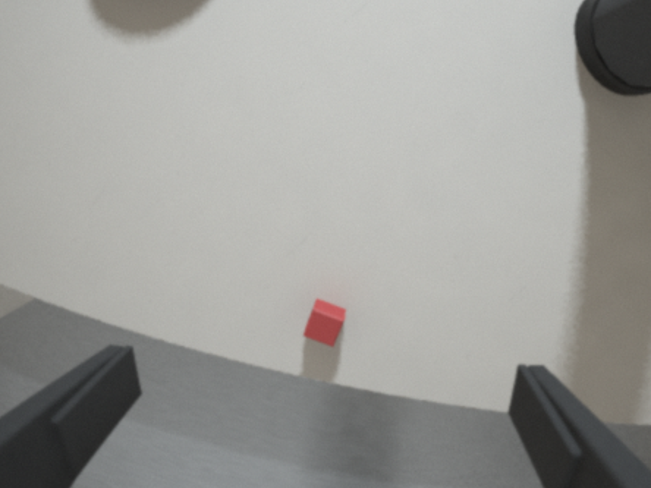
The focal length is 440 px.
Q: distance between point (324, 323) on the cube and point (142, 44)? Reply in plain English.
The Euclidean distance from point (324, 323) on the cube to point (142, 44) measures 24.9 cm.
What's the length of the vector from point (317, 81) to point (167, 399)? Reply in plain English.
The direct distance between point (317, 81) and point (167, 399) works out to 41.3 cm.
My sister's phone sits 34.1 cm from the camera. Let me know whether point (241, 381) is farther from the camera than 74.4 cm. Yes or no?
No.
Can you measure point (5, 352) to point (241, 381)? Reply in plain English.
Taking depth into account, point (5, 352) and point (241, 381) are 33.7 cm apart.
